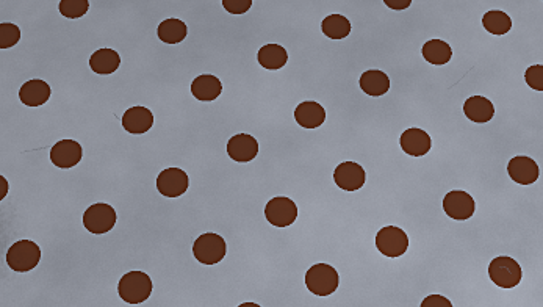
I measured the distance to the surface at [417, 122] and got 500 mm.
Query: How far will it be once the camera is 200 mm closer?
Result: Going by the figure you gave, it's 300 mm.
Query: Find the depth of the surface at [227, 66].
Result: It's 513 mm away.
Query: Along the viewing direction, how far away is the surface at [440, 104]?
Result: It's 505 mm away.
